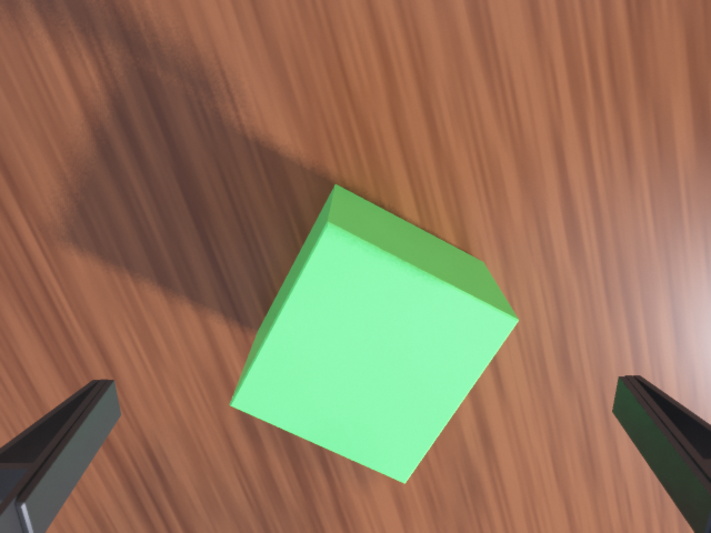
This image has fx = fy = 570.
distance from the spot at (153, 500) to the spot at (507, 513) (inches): 5.4
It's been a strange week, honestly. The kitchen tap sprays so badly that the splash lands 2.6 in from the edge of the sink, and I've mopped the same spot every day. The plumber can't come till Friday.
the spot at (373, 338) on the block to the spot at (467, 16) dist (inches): 3.7
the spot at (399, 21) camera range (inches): 6.4
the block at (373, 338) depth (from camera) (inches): 5.7
